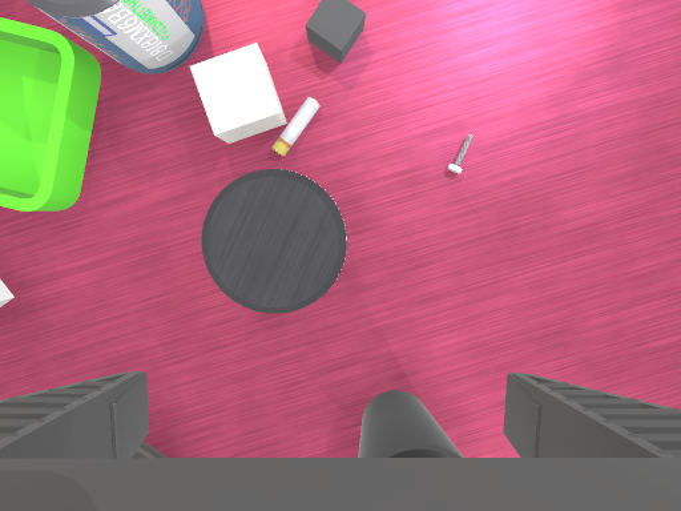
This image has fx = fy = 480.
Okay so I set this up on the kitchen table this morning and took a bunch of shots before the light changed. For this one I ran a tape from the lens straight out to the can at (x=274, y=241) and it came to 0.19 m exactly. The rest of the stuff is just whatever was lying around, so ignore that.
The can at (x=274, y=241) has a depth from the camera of 0.19 m.
